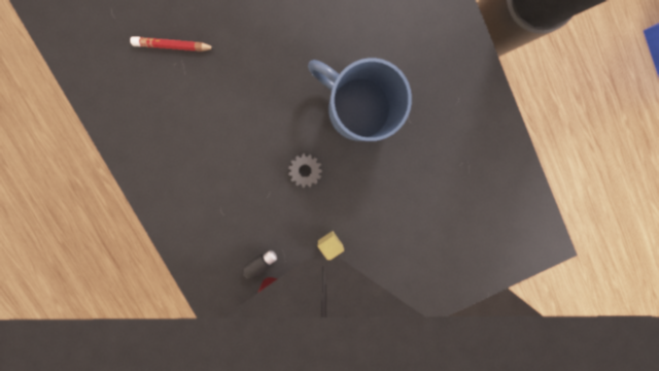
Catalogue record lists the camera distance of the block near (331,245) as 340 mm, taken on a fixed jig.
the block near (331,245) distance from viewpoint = 340 mm
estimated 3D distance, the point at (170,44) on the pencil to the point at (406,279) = 341 mm
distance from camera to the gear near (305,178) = 341 mm
